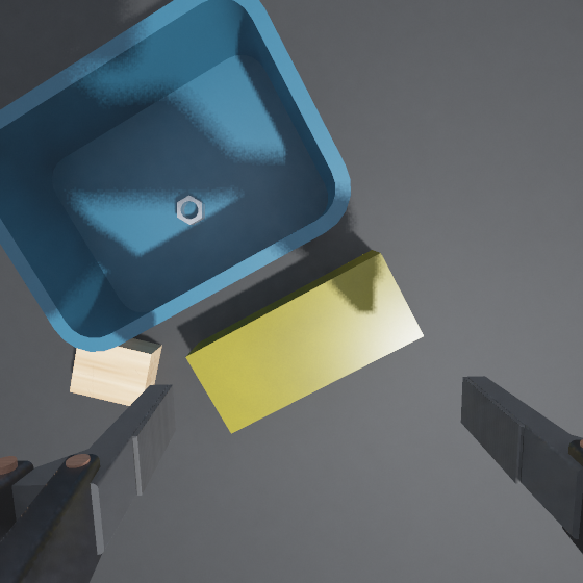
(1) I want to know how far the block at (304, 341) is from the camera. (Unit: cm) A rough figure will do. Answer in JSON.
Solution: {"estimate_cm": 21}
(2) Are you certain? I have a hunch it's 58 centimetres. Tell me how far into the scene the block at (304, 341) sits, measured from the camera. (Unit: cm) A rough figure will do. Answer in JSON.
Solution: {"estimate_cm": 21}
